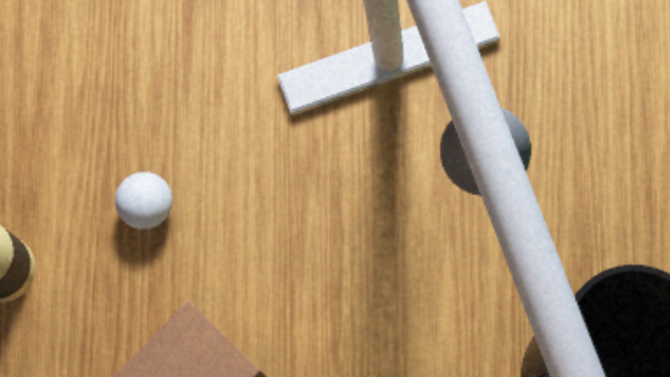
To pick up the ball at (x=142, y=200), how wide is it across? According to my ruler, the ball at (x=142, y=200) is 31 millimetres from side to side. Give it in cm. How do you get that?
Actual size = 3.1 cm, as given
No estimate is needed, so the answer is 3.1 cm.
